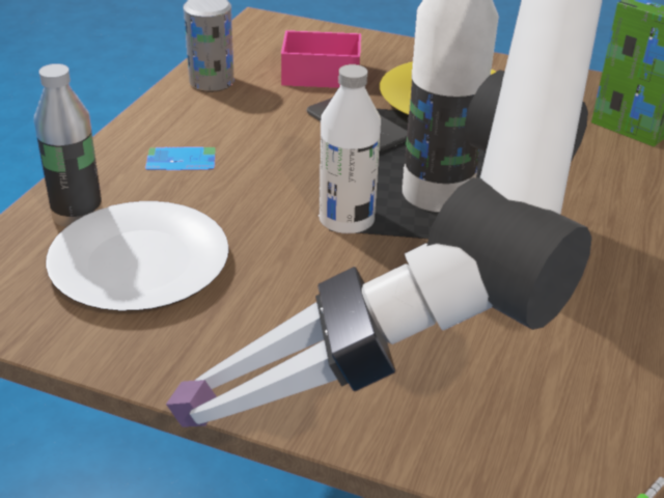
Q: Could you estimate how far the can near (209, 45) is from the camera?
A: It's roughly 131.2 centimetres from the lens.
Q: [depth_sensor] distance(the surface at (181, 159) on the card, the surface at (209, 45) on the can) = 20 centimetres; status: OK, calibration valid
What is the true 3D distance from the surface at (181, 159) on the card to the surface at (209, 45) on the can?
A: Using the given value, 20 centimetres.
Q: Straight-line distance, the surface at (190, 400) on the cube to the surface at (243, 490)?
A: It comes to 92.3 centimetres.
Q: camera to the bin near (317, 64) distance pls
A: Depth: 136.8 centimetres.
